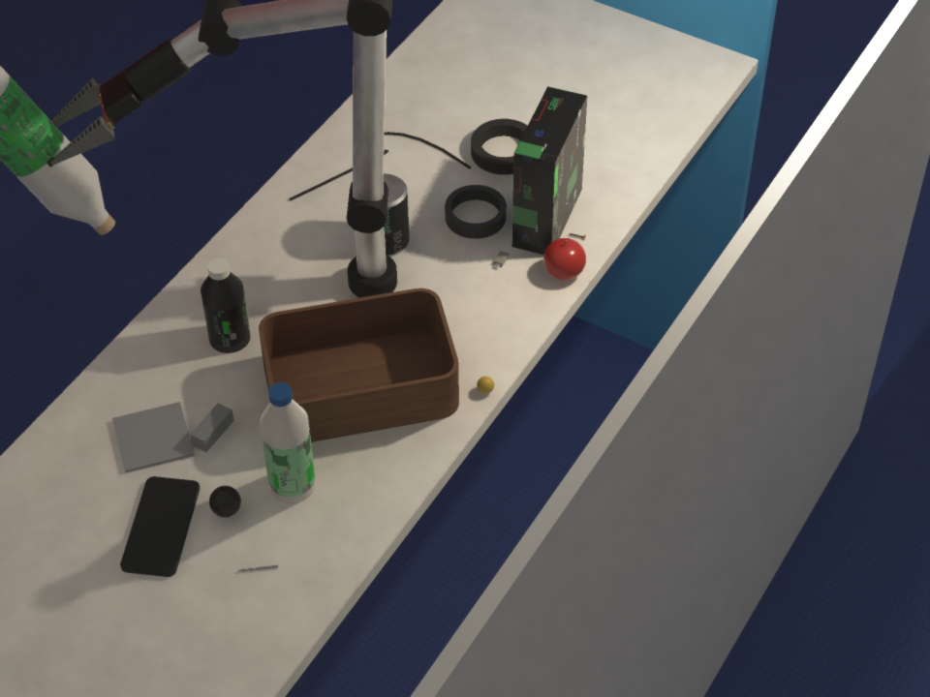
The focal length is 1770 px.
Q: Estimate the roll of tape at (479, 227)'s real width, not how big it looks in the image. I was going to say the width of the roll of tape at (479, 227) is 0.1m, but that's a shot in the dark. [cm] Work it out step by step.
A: Depth ≈ 273.6 cm
Opposite edges: (445, 212), (506, 212)
Size in the image = 506 - 445 = 61 px
Real size = depth * size in the image / focal length = 273.6 * 61 / 1770 = 9.4 cm
